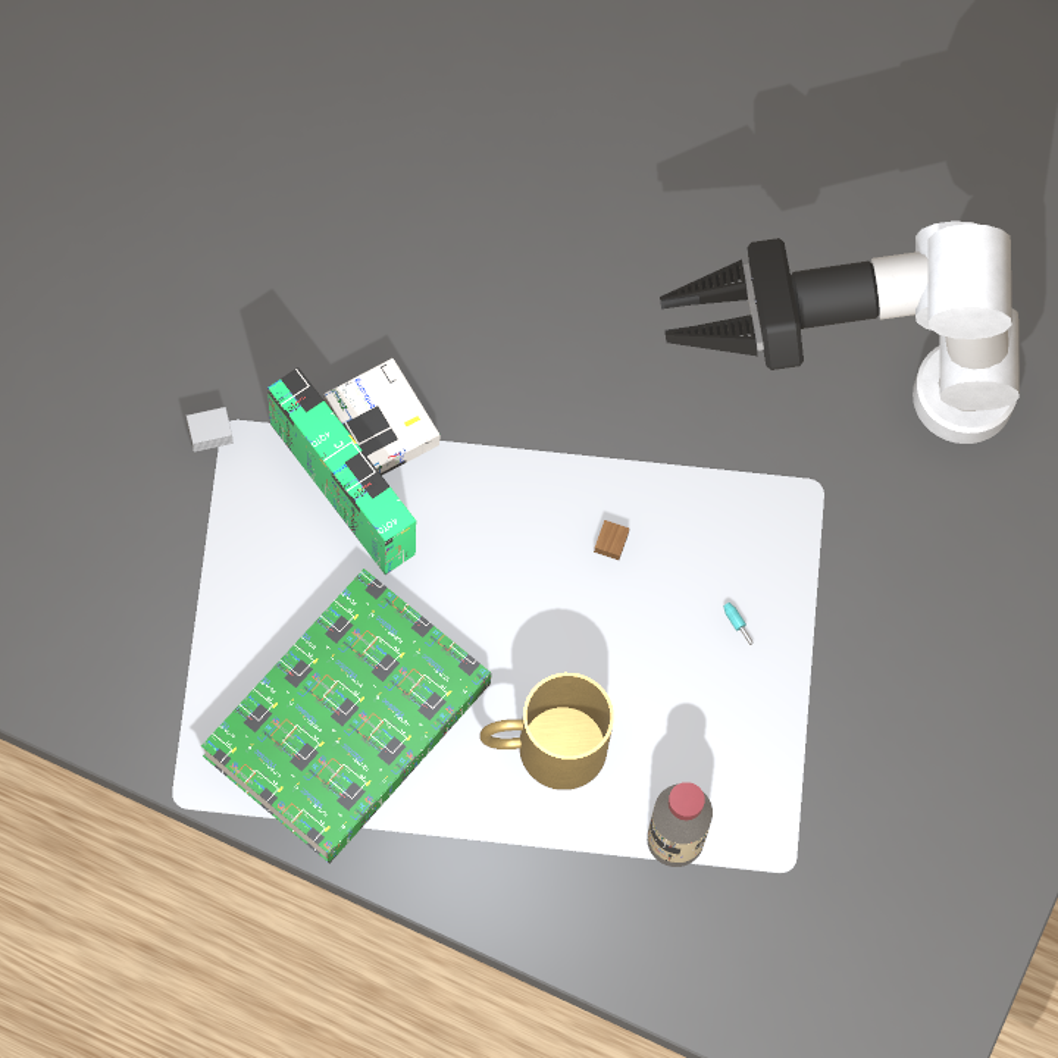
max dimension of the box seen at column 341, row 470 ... 0.2 metres
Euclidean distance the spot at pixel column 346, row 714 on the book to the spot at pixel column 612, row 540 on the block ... 0.29 metres
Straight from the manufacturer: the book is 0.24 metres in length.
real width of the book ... 0.17 metres
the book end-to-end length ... 0.24 metres
